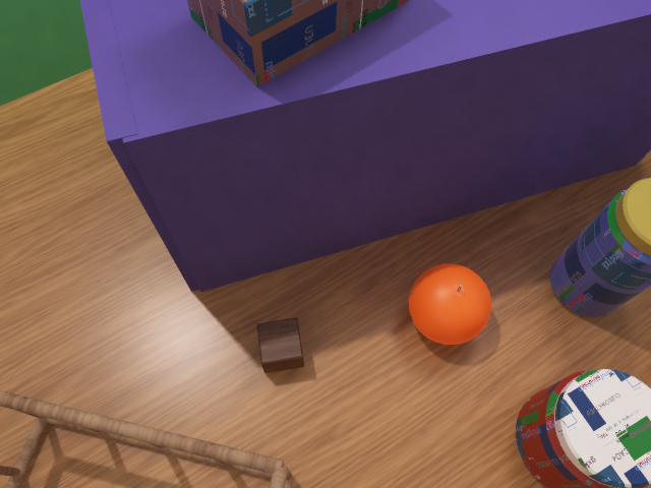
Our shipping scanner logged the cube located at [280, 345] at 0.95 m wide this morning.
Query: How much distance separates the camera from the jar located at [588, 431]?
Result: Roughly 0.384 m
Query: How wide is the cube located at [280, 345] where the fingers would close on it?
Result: About 0.035 m, going by the photo. Is 0.95 m a typo?
